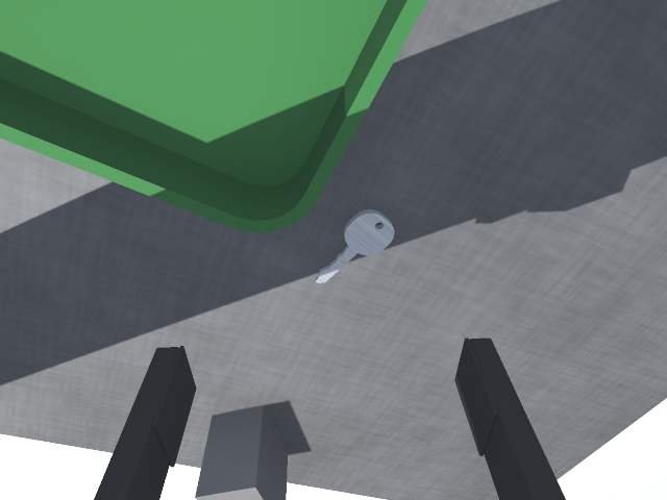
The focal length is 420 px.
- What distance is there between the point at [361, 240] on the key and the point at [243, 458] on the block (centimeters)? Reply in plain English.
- They're about 15 cm apart.
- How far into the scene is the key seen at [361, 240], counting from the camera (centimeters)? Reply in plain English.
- Somewhere near 20.1 cm.
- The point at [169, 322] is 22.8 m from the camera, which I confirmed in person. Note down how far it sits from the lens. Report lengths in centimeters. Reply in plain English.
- About 22.8 cm, going by the photo. Is 22.8 m a typo?
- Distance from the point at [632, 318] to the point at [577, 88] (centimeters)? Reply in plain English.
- Roughly 15.1 cm.
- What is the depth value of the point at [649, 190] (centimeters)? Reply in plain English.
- Its depth is about 19.8 cm.
